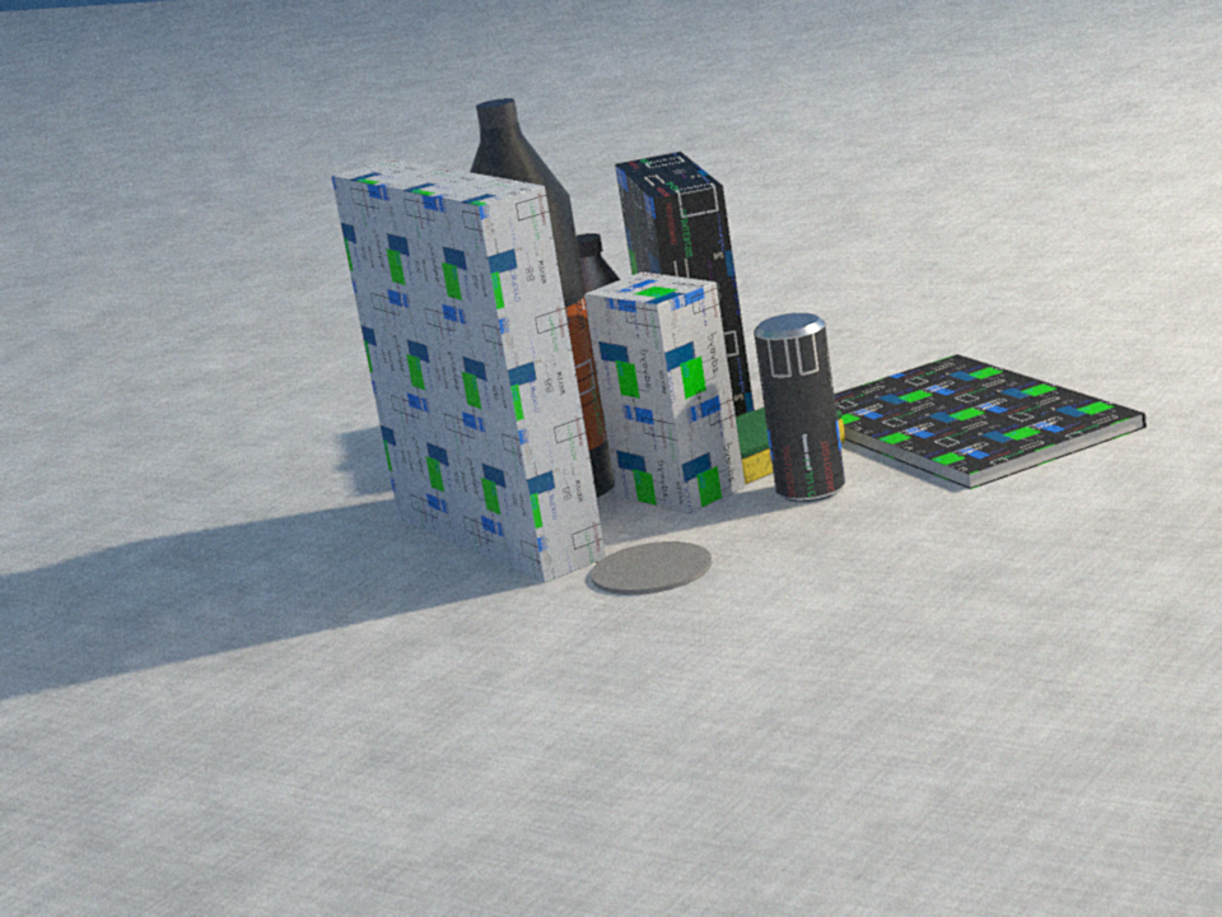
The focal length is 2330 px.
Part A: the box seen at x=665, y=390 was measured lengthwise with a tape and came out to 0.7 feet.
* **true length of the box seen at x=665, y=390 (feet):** 0.7
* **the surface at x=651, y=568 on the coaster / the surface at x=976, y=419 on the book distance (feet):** 1.2
